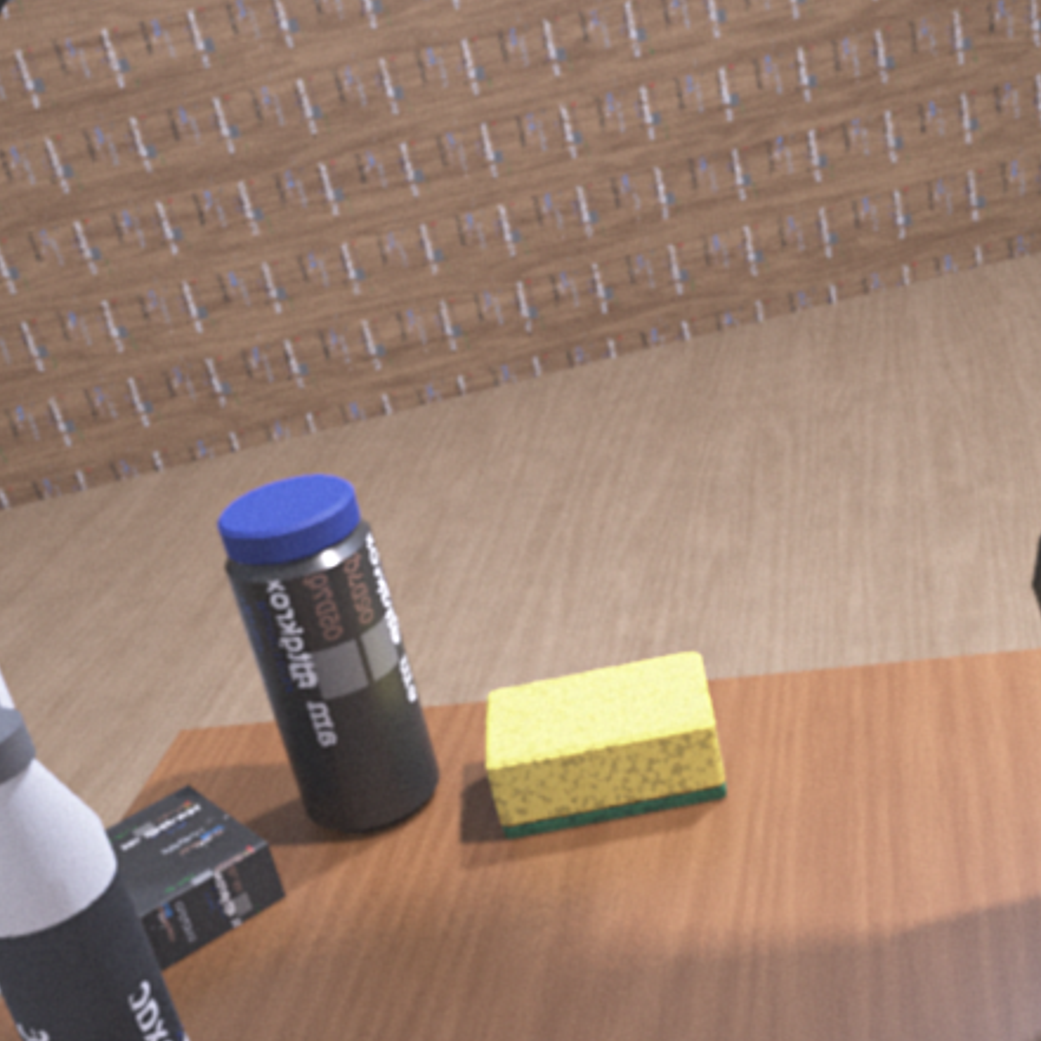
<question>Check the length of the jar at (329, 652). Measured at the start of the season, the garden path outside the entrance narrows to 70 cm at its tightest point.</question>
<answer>15.1 cm</answer>
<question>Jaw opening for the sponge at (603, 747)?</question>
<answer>6.5 cm</answer>
